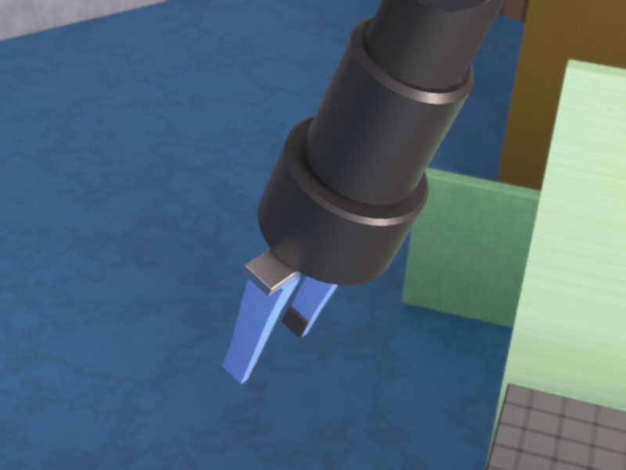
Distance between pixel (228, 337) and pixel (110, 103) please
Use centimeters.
around 106 cm
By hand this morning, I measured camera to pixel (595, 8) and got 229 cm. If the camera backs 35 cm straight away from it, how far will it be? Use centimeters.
264 cm
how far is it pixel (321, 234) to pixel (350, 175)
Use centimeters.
around 3.4 cm
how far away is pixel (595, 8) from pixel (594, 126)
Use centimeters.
around 134 cm
